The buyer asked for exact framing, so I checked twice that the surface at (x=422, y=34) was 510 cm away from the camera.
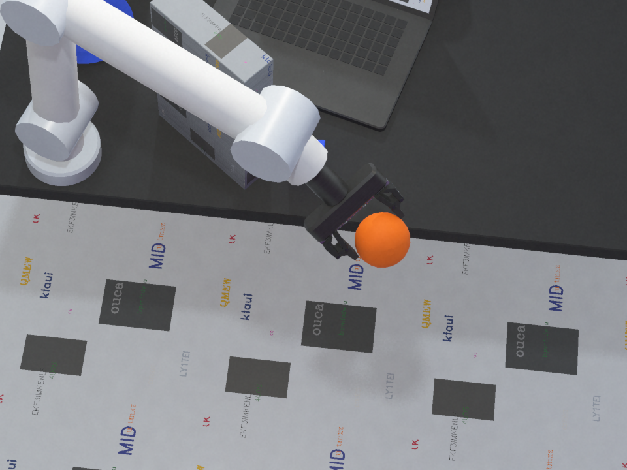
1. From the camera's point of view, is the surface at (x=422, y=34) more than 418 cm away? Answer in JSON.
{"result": true}
